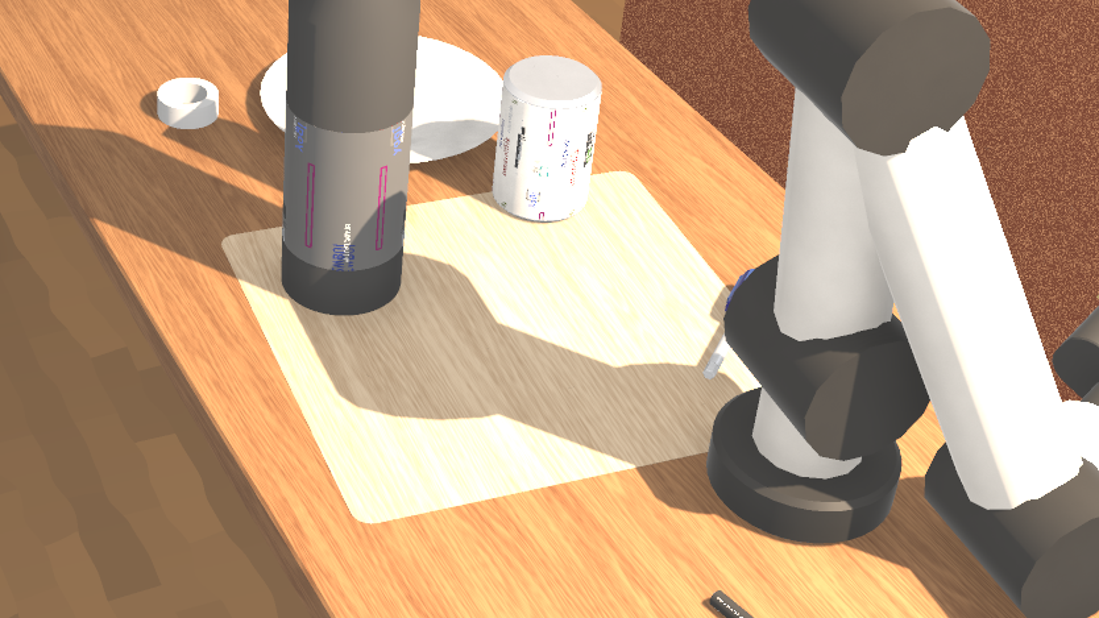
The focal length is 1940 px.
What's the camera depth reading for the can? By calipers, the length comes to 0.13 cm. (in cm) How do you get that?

0.13 cm can't be right, so I'll go by the picture.
Real size ≈ 12.6 cm
Edge pixels: (535, 220), (556, 55)
Size in the image = √((556 − 535)² + (220 − 55)²) = 166 px
Depth = focal length × real size / size in the image = 1940 × 12.6 / 166 = 147.3 cm
